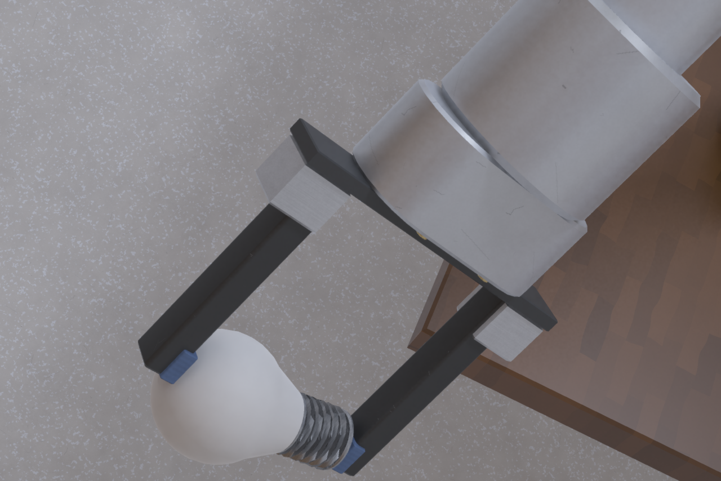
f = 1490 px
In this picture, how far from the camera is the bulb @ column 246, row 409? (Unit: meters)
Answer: ~0.531 metres
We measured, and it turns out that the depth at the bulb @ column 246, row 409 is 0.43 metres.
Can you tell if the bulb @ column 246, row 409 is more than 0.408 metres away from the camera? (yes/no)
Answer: Yes
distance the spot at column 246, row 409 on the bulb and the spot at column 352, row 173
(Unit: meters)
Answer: ~0.077 metres
